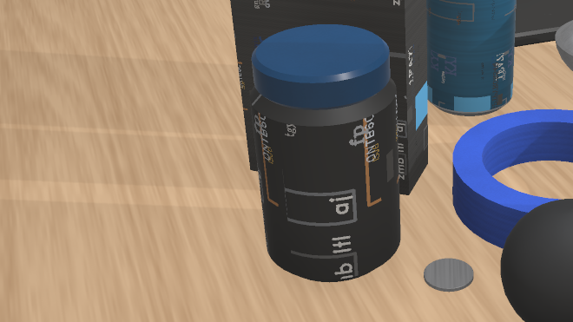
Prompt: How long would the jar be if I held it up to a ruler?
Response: approx. 11.3 centimetres

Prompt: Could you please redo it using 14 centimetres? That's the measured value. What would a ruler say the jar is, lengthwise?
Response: 14 centimetres

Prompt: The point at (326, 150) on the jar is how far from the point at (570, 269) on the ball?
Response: approx. 13.5 centimetres

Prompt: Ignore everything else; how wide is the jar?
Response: approx. 7.5 centimetres

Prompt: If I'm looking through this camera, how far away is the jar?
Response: approx. 48.4 centimetres

